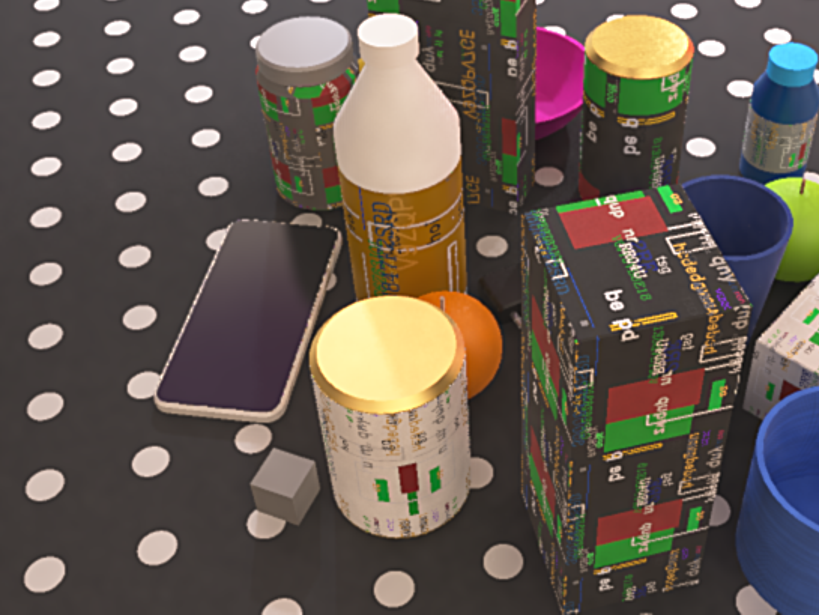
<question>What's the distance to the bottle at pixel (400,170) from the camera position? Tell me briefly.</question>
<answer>Depth: 610 mm.</answer>
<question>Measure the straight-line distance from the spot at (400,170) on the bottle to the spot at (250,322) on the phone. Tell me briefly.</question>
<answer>I'd say 161 mm.</answer>
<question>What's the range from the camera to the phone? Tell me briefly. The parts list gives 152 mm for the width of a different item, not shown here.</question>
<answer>Maybe 705 mm.</answer>
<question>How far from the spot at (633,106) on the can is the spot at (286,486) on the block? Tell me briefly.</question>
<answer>They're about 303 mm apart.</answer>
